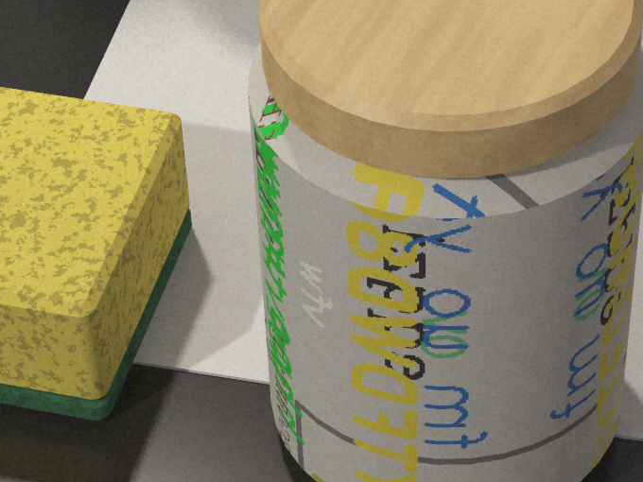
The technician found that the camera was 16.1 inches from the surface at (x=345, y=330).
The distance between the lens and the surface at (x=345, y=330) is 16.1 inches.
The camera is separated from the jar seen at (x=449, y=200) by 14.9 inches.
